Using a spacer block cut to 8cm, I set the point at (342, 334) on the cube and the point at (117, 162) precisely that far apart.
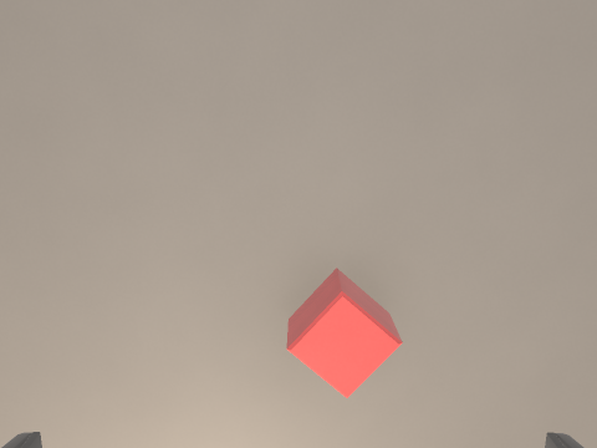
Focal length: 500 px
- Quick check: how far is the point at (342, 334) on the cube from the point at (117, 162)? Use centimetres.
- 8 centimetres
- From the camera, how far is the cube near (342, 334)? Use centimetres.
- 13.3 centimetres
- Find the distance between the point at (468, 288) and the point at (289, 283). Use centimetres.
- 5.4 centimetres
